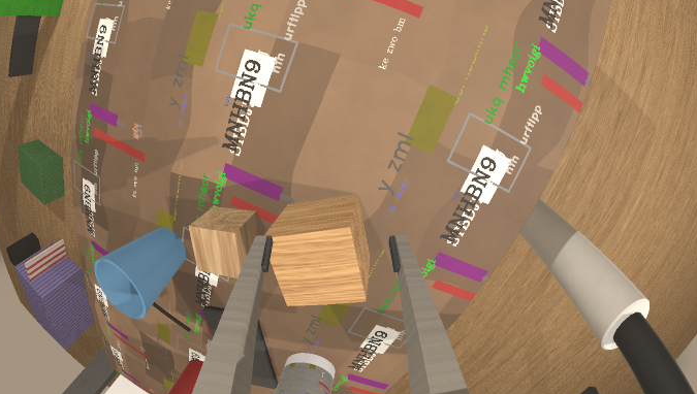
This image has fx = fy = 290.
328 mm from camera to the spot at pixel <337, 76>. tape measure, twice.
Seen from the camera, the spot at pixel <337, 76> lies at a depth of 328 mm.
